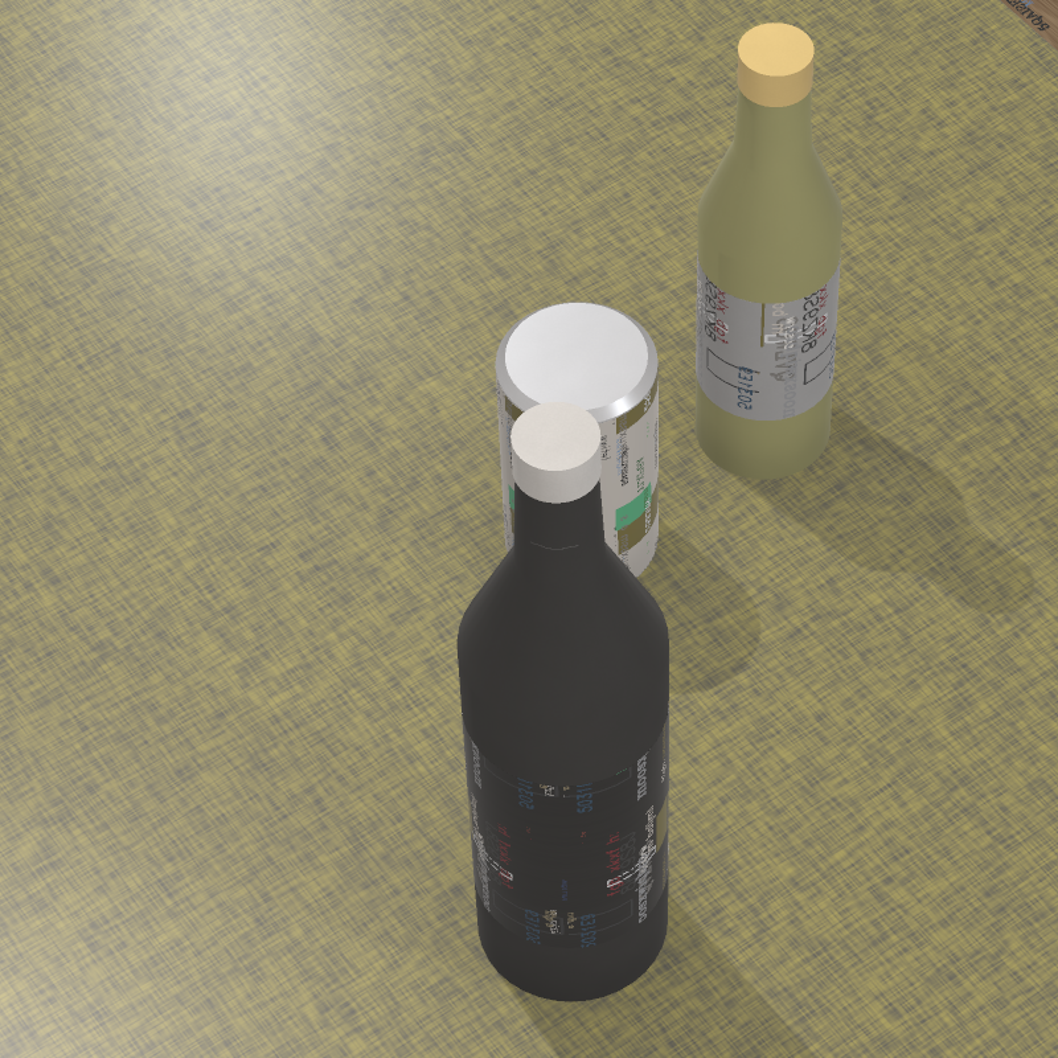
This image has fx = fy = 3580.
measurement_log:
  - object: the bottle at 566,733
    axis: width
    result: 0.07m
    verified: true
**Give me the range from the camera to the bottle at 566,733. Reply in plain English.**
The scene depth at the bottle at 566,733 is 1.2m.

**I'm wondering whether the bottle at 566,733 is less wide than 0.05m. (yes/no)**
no

